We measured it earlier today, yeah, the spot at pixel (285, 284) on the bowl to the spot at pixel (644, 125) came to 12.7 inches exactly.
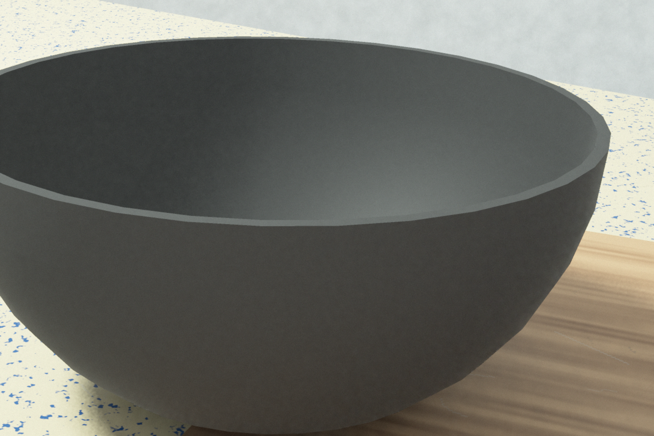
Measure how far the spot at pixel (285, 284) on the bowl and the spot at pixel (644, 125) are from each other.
The segment joining the spot at pixel (285, 284) on the bowl and the spot at pixel (644, 125) has a length of 12.7 inches.

